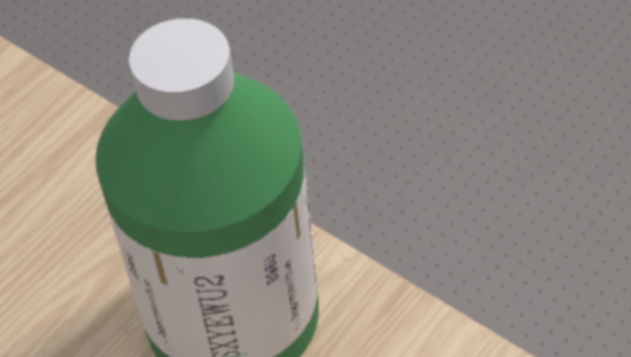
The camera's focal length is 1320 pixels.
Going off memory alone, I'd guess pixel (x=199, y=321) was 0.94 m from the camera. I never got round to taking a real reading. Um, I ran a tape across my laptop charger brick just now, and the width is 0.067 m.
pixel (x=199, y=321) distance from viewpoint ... 0.46 m
